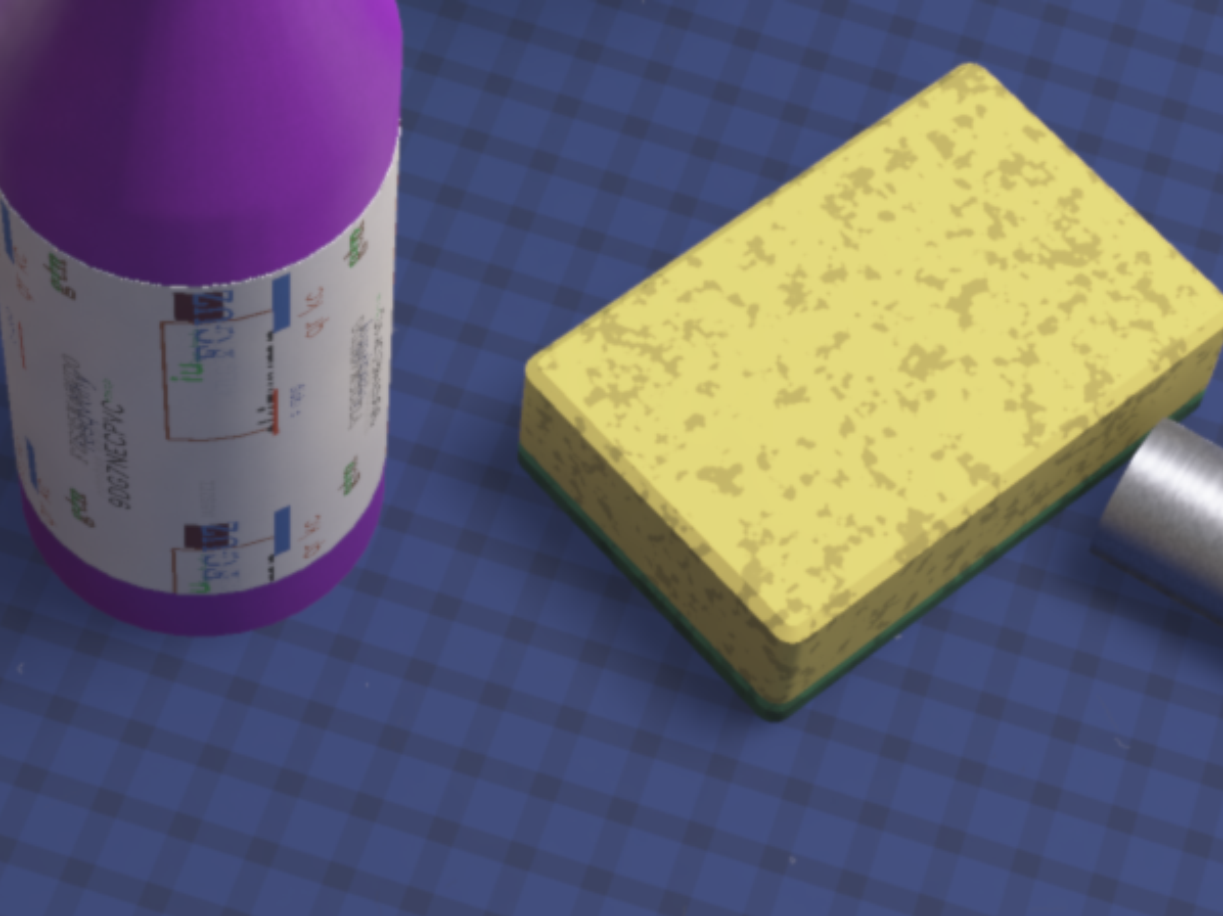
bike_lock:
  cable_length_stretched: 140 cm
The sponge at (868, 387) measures 7 cm across.
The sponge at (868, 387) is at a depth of 67 cm.
